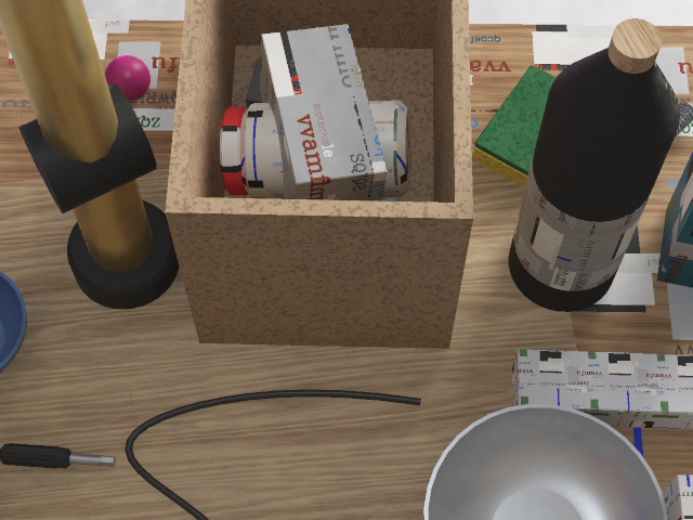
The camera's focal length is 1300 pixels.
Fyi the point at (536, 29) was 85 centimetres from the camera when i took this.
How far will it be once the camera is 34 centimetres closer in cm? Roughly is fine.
It works out to 51 centimetres.
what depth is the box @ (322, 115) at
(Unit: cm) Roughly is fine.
67 centimetres from the camera.
